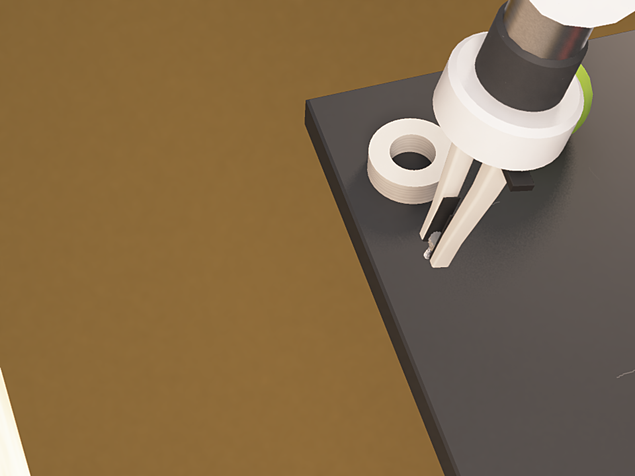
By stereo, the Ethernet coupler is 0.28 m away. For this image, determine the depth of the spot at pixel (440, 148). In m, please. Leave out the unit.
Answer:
1.63
